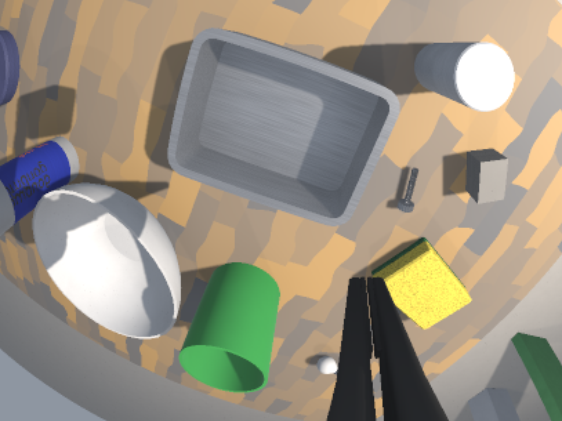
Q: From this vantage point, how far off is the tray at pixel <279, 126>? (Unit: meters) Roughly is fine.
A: 0.24
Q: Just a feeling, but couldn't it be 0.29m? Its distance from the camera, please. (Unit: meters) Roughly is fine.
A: 0.24
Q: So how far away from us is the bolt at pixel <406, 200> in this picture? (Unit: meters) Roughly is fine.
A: 0.25
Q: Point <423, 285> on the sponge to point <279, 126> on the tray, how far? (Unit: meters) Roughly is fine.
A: 0.2
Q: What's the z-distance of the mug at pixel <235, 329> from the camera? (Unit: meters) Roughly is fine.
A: 0.24
